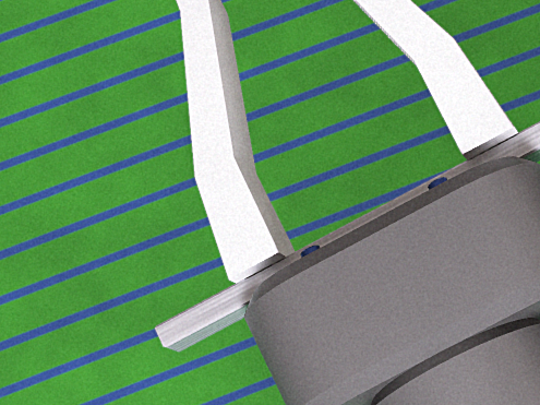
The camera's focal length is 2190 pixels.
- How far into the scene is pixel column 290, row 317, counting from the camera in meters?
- 0.509 meters
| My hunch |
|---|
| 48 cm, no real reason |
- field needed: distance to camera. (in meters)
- 0.509 meters
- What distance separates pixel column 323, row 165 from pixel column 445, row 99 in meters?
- 1.041 meters
